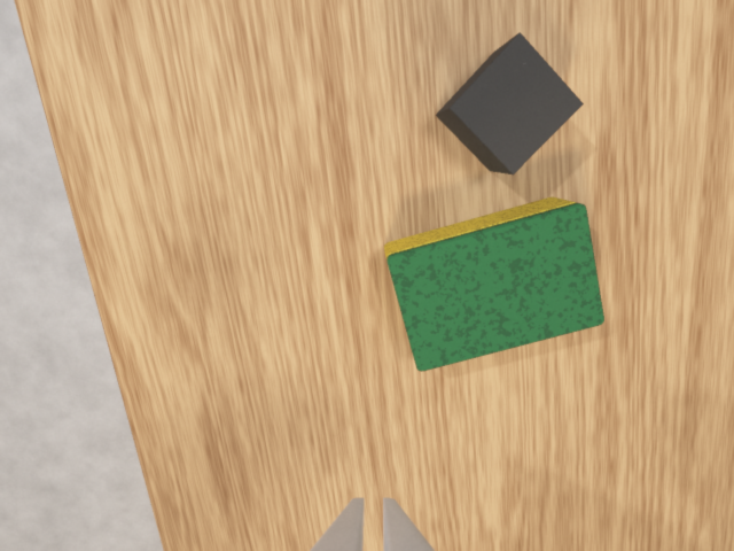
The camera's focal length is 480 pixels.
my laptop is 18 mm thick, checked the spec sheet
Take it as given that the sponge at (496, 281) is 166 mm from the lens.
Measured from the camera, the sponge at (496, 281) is 166 mm away.
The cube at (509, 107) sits 149 mm from the camera.
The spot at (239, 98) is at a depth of 175 mm.
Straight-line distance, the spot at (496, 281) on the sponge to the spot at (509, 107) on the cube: 57 mm.
